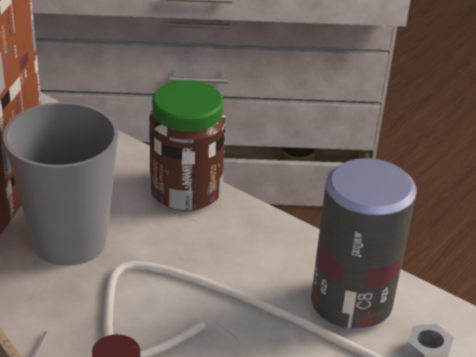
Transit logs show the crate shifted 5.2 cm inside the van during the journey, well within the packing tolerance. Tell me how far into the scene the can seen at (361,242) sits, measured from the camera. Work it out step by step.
Physical size ≈ 13.2 cm
Opposite edges: (350, 328), (375, 159)
Apparent size = √((375 - 350)² + (328 - 159)²) = 171 px
Focal length ≈ 1070 px
Depth = focal length · physical size / apparent size = 1070 · 13.2 / 171 = 82.6 cm
